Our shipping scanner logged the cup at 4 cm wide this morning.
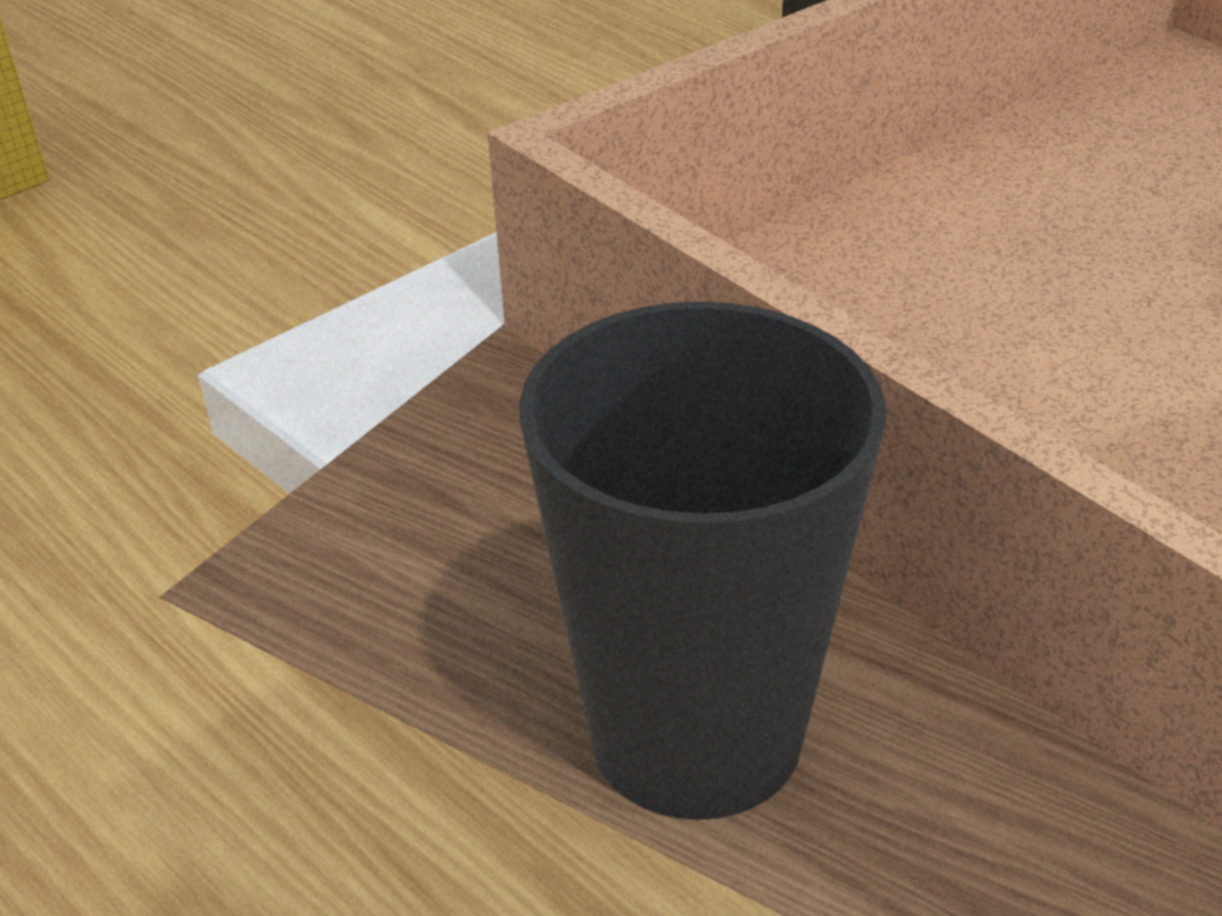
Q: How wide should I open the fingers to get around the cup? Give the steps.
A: Physical span ≈ 4.0 cm (as stated)
So the width is 4.0 cm.
